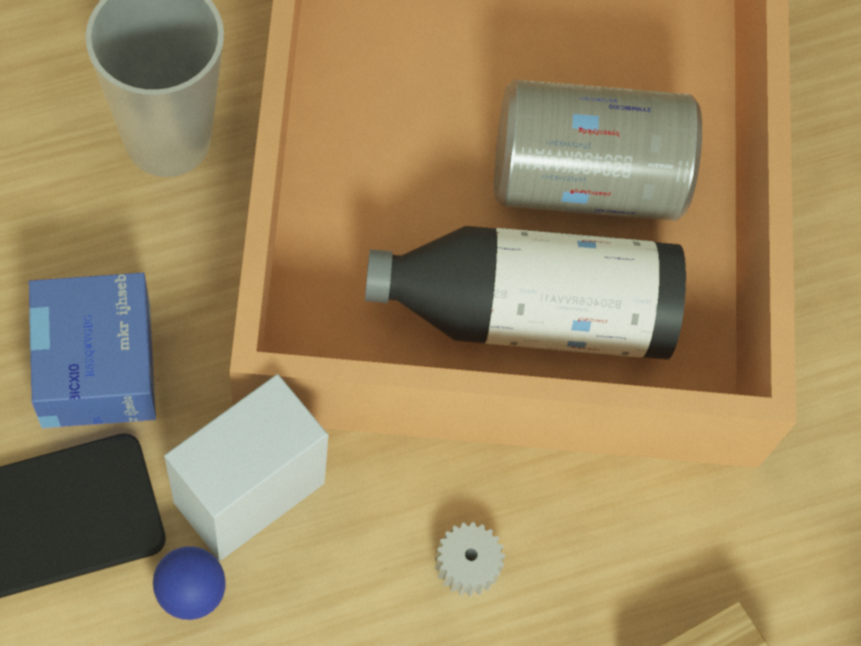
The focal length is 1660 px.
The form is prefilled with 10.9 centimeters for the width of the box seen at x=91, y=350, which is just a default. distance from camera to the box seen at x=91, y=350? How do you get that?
Physical size ≈ 6.7 cm
Edge pixels: (30, 353), (151, 346)
Apparent size = √((151 − 30)² + (353 − 346)²) = 121 px
Depth = focal length × physical size ÷ apparent size = 1660 × 6.7 ÷ 121 = 91.9 cm
